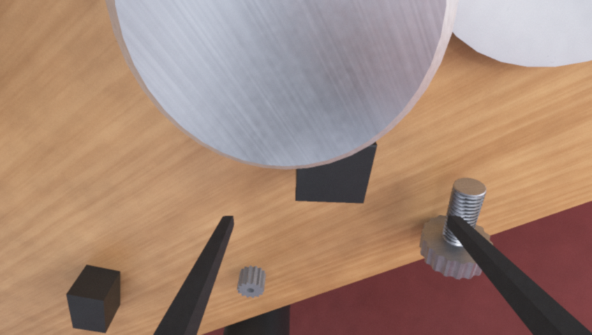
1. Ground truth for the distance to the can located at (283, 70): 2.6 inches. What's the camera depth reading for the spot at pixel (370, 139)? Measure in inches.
3 inches from the camera.
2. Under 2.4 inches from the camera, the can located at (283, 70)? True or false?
False.
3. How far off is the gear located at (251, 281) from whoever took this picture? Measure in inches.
That's 10.9 inches.
